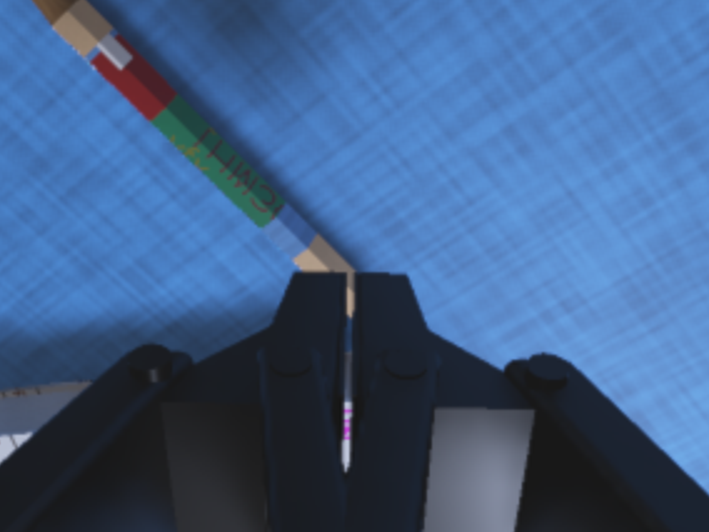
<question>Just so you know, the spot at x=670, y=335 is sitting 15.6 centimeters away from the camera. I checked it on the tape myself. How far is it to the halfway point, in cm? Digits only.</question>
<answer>7.8</answer>
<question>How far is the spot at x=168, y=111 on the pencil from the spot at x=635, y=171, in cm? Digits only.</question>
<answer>7.6</answer>
